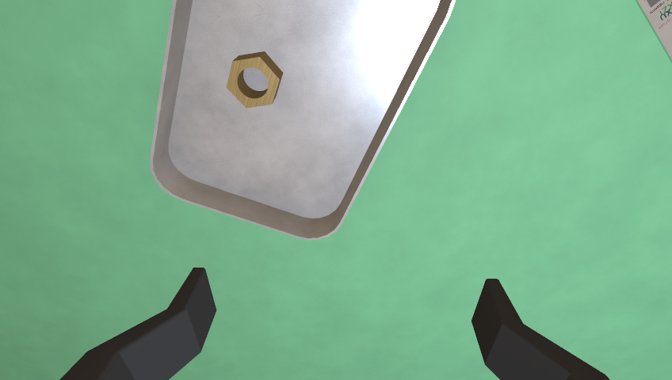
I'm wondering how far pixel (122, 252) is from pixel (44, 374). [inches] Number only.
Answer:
12.9
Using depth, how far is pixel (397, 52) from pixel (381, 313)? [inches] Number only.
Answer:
12.7
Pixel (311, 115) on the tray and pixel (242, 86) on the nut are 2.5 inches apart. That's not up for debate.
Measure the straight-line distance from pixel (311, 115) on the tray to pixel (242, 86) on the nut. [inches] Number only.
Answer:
2.5
